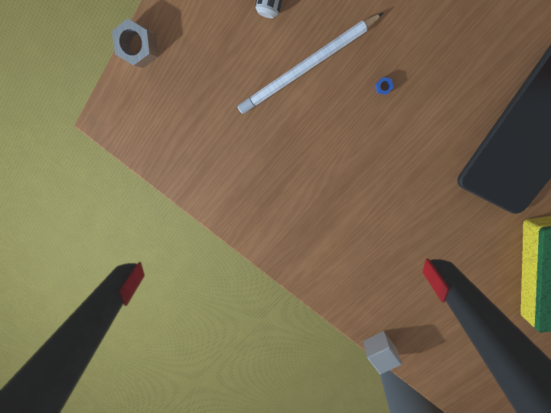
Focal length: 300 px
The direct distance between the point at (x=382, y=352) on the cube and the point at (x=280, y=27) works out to 13.2 inches.
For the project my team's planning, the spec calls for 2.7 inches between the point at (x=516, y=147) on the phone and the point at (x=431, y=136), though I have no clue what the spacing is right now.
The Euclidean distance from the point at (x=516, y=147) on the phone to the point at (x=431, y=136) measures 2.8 inches.
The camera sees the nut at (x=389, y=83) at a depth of 10.4 inches.
